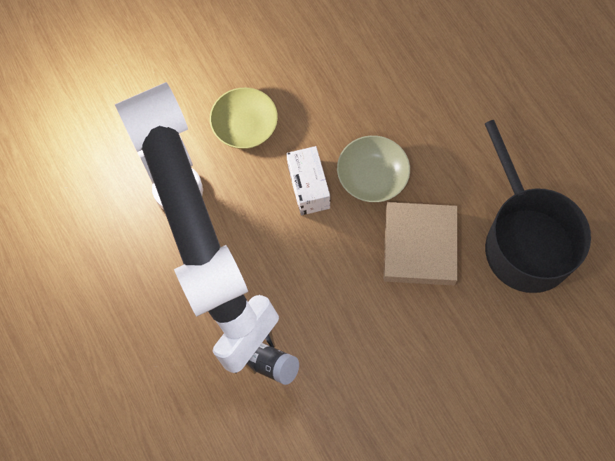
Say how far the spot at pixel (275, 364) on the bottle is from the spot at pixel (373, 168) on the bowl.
The straight-line distance between the spot at pixel (275, 364) on the bottle and the spot at pixel (373, 168) on the bowl is 63 cm.
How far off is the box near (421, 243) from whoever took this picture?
The z-distance from the camera to the box near (421, 243) is 180 cm.
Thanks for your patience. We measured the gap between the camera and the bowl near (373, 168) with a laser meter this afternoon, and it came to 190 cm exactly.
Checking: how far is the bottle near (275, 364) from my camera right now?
The distance from the camera to the bottle near (275, 364) is 144 cm.
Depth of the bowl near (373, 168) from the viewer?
The range from the camera to the bowl near (373, 168) is 190 cm.
